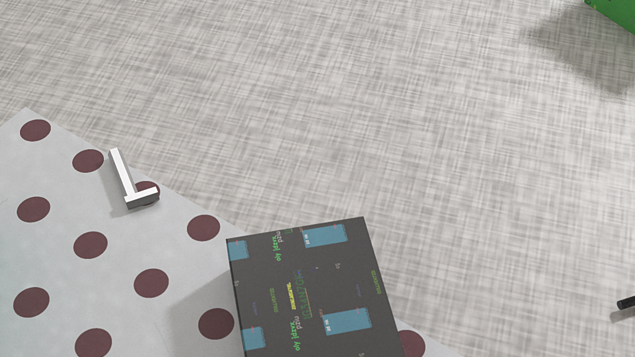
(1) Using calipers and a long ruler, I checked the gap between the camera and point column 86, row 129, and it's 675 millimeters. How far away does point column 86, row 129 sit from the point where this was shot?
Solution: 675 millimeters
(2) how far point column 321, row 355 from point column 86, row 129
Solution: 288 millimeters
